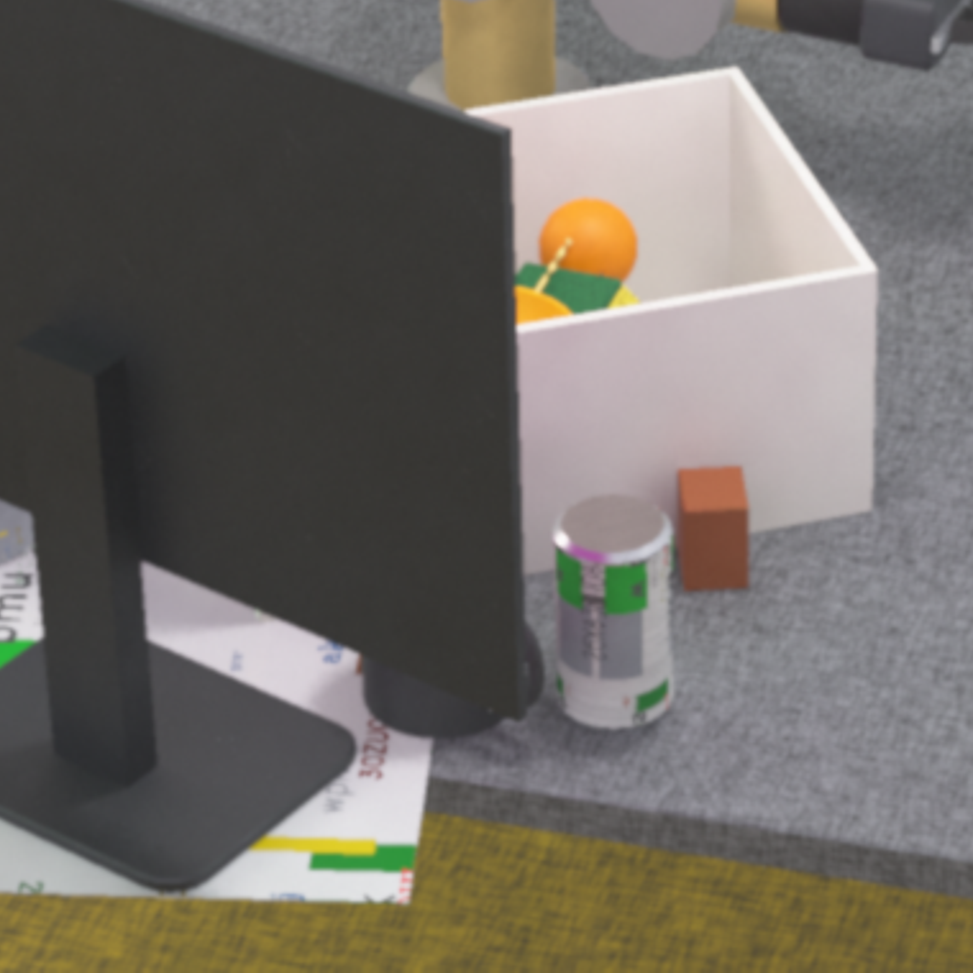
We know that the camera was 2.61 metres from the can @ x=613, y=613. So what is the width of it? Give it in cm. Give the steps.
Distance ≈ 261.0 cm (your figure)
Edges: (556, 611), (672, 611)
Span in pixels = 672 − 556 = 116 px
Focal length ≈ 4680 px
Actual span = distance × span in pixels ÷ focal length = 261.0 × 116 ÷ 4680 = 6.5 cm
